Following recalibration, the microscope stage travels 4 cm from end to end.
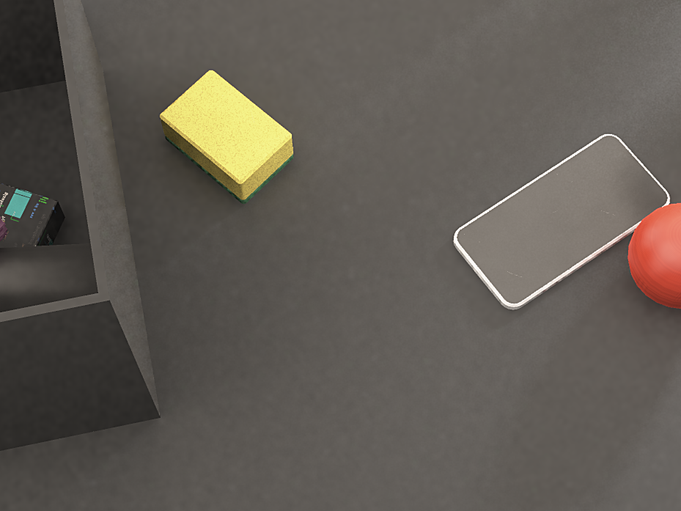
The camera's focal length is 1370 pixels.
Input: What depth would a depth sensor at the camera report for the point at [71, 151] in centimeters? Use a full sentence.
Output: Relative to the camera, the point at [71, 151] sits at a depth of 107 cm.
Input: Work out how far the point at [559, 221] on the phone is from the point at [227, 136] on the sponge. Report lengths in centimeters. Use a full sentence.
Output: The Euclidean distance from the point at [559, 221] on the phone to the point at [227, 136] on the sponge measures 26 cm.
